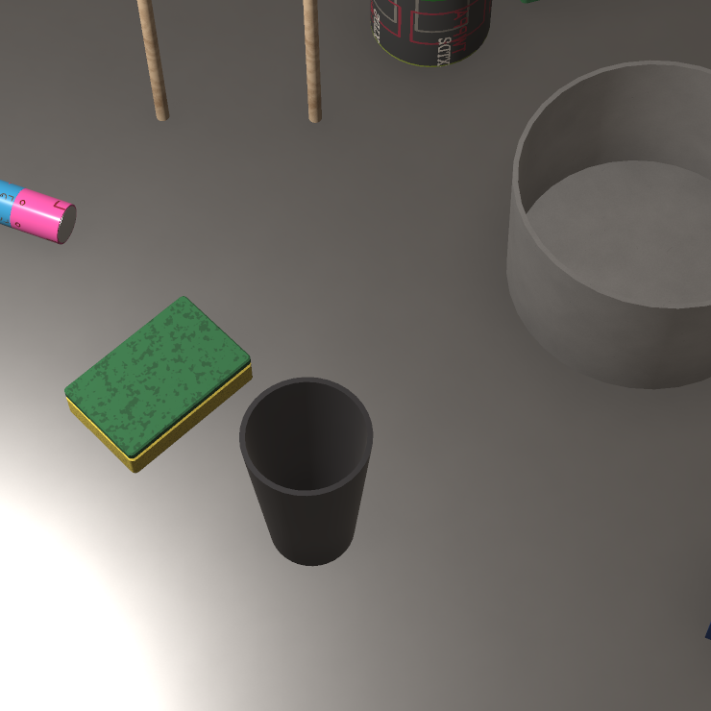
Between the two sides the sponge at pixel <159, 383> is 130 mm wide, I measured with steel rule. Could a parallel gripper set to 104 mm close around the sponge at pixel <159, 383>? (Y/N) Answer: N
